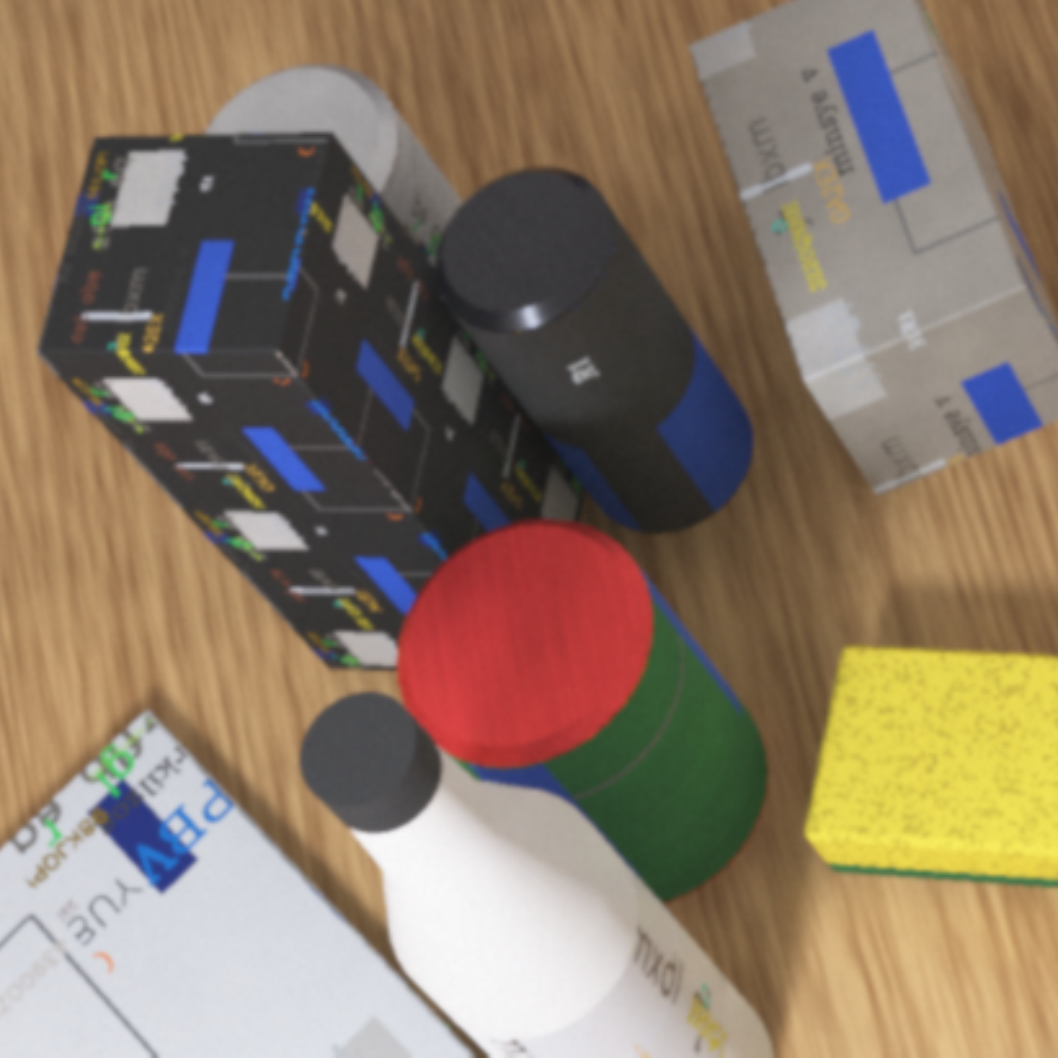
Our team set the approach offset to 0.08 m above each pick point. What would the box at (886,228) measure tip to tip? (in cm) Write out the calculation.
Depth ≈ 132.0 cm
Edge pixels: (795, 2), (971, 456)
Size in pixels = √((971 − 795)² + (456 − 2)²) = 487 px
Focal length ≈ 4470 px
Actual size = depth × size in pixels ÷ focal length = 132.0 × 487 ÷ 4470 = 14.4 cm
